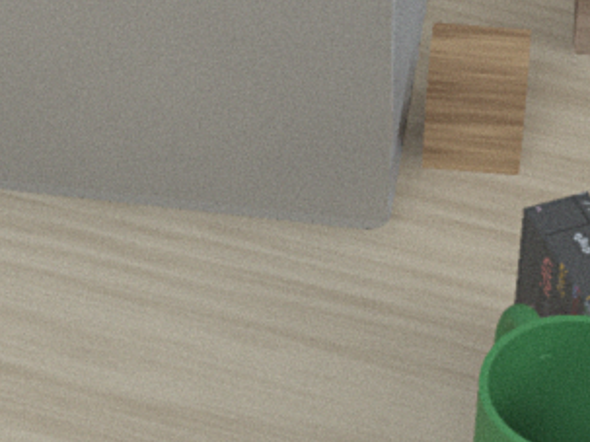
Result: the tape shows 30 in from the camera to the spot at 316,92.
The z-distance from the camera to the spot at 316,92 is 30 in.
